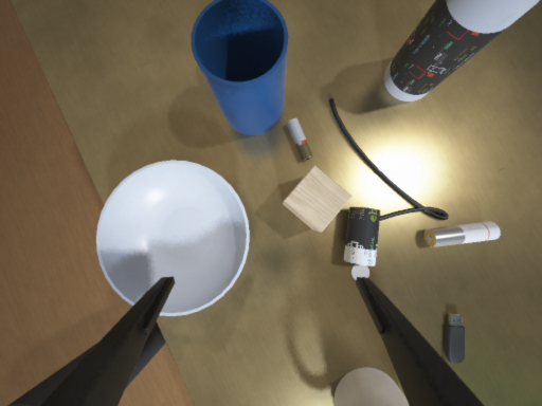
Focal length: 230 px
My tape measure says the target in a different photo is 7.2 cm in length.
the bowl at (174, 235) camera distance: 27.2 cm
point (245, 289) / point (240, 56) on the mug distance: 26.4 cm
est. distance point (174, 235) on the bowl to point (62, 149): 125.8 cm
